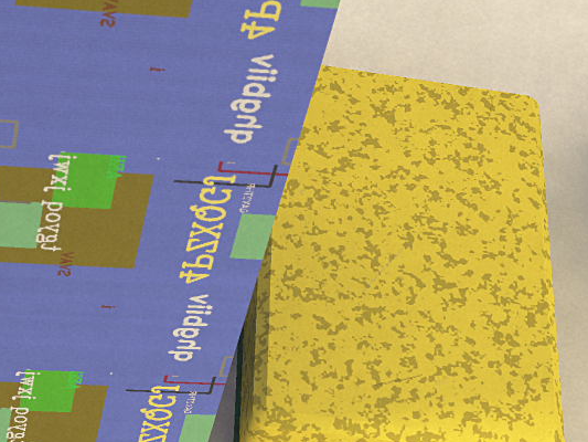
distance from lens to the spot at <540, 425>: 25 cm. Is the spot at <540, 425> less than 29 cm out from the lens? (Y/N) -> Y
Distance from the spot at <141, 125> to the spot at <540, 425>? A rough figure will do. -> 8 cm
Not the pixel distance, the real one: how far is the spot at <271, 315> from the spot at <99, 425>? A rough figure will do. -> 3 cm
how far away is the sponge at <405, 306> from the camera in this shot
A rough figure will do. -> 26 cm
